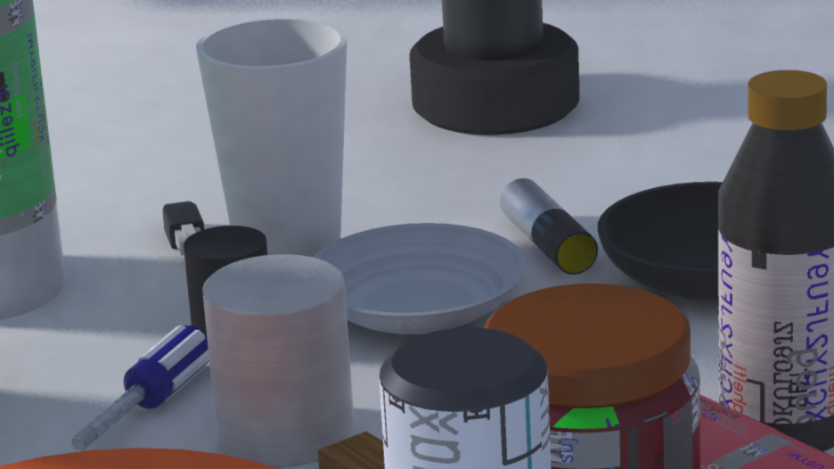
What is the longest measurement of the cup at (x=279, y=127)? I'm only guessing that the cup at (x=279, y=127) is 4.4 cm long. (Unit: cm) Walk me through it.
Depth ≈ 121.6 cm
Edge pixels: (265, 236), (272, 17)
Size in pixels = √((272 − 265)² + (236 − 17)²) = 219 px
Focal length ≈ 2700 px
Real size = depth × size in pixels / focal length = 121.6 × 219 / 2700 = 9.9 cm
